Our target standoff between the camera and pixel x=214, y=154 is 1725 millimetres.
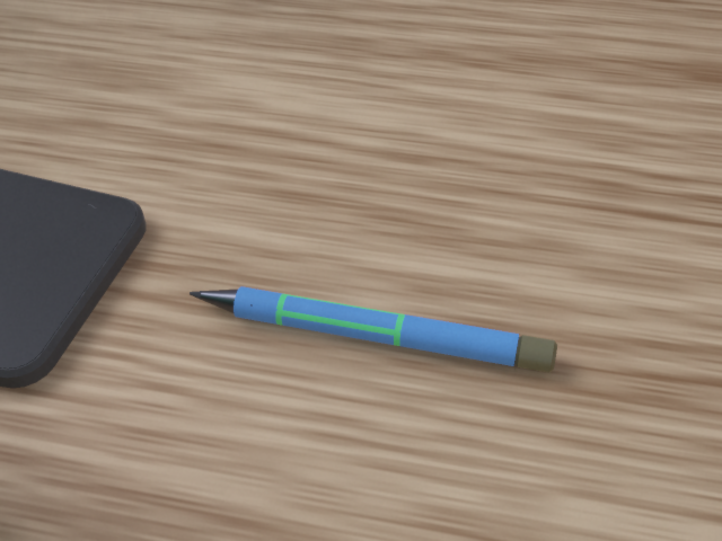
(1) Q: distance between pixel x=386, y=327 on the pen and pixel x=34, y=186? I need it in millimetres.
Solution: 130 millimetres.
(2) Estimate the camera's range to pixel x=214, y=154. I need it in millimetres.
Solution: 334 millimetres.
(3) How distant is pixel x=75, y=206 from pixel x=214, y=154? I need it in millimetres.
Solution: 53 millimetres.
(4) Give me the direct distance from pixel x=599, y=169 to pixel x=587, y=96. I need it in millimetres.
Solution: 40 millimetres.
